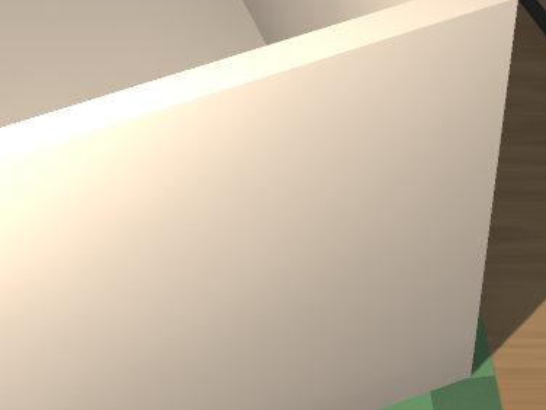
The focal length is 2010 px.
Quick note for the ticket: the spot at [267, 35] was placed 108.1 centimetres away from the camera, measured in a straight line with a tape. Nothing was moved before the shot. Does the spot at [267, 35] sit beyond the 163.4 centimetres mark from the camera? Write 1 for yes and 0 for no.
0
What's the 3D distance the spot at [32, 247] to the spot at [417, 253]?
Around 18.6 centimetres
